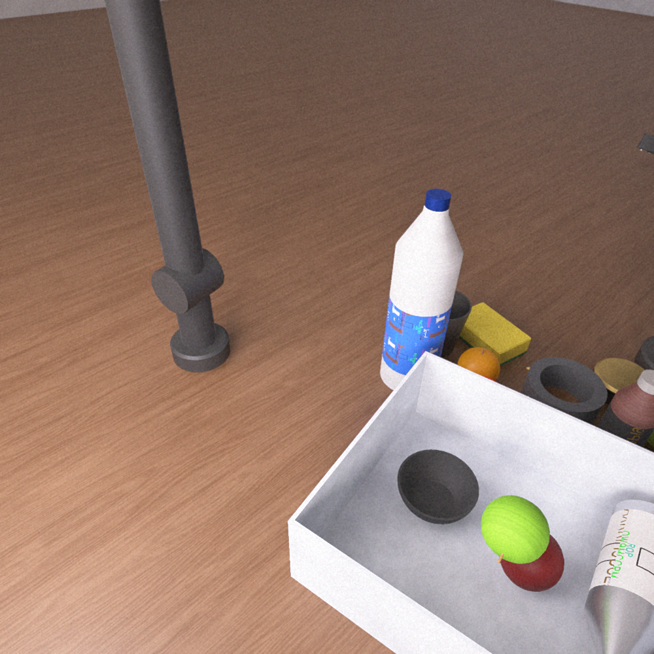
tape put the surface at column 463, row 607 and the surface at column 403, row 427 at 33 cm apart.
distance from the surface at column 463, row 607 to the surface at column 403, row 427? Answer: 33 cm
